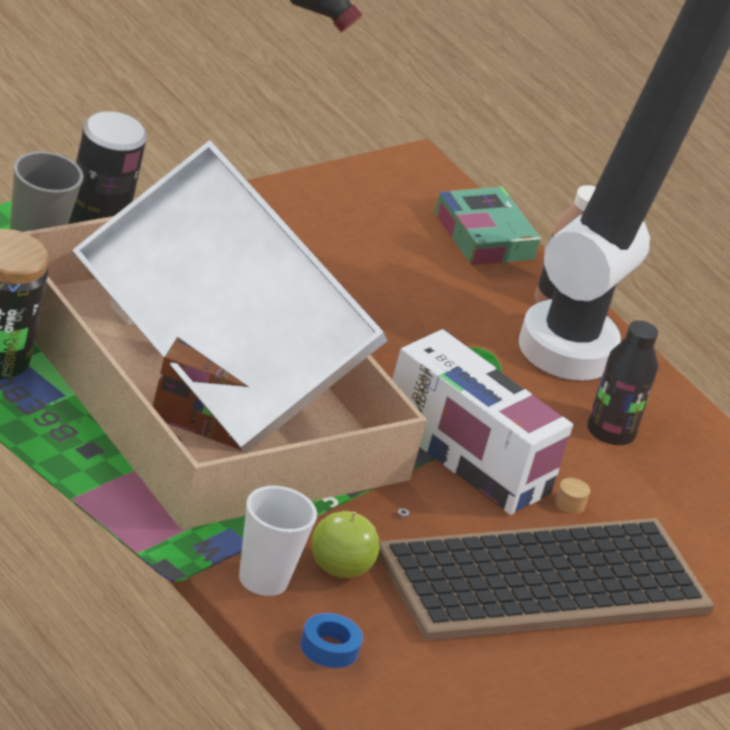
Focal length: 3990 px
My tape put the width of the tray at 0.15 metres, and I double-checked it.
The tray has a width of 0.15 metres.
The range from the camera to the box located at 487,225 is 3.61 metres.
